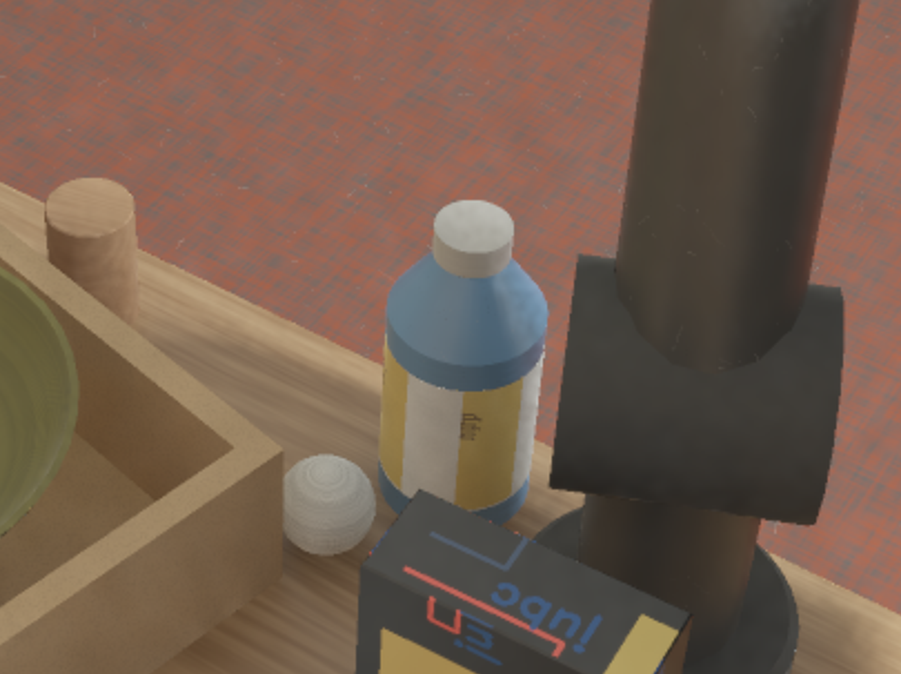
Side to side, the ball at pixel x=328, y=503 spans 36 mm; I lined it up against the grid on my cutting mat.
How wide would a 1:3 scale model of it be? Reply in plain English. That would be 12 mm.
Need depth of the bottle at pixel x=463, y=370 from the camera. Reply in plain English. The range from the camera to the bottle at pixel x=463, y=370 is 850 mm.
